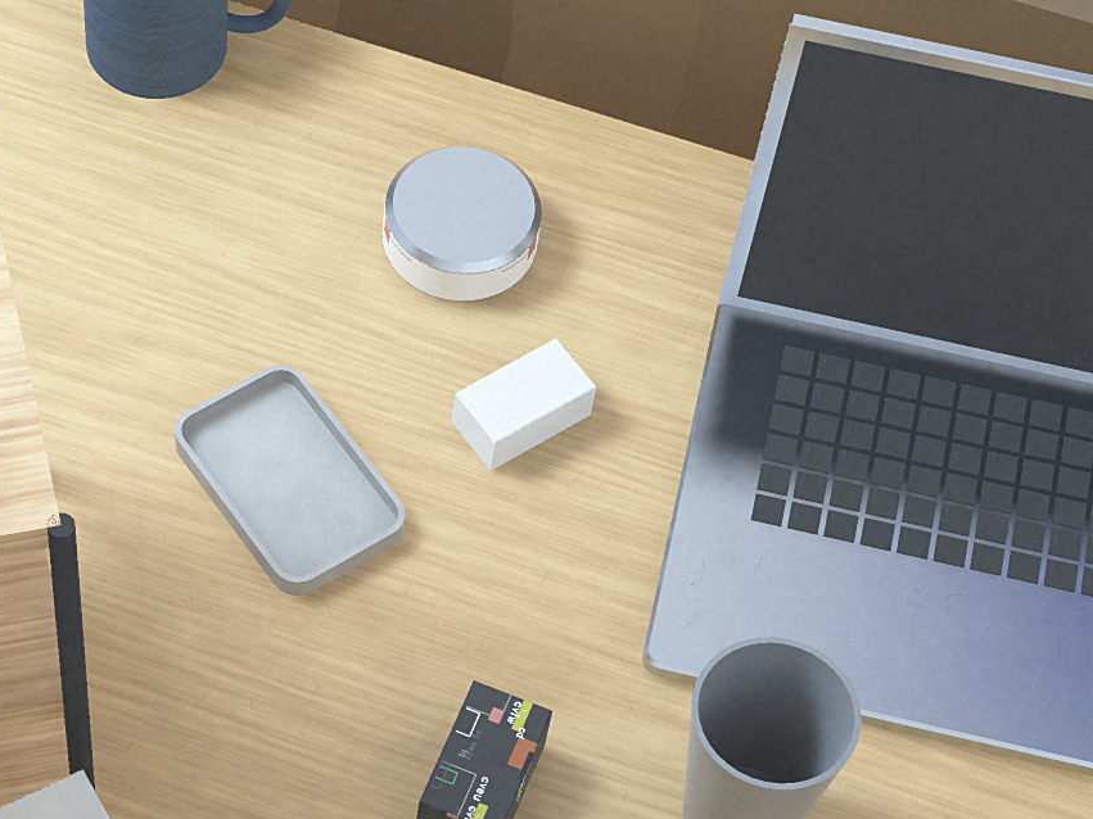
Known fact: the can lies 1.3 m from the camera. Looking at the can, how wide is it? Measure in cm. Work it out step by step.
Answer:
Depth ≈ 130.0 cm, as given
Edges: (385, 213), (539, 233)
Size in pixels = √((539 - 385)² + (233 - 213)²) = 155 px
Focal length ≈ 2990 px
True size = depth × size in pixels / focal length = 130.0 × 155 / 2990 = 6.7 cm
